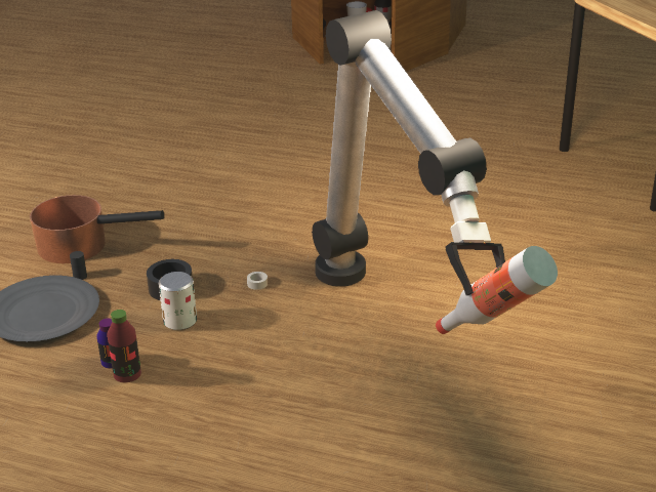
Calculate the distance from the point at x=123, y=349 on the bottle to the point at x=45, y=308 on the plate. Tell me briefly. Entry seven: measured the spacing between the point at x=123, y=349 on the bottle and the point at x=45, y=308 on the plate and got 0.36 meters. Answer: 0.36 meters
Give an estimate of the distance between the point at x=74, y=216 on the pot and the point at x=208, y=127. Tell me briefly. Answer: Straight line: 0.65 meters.
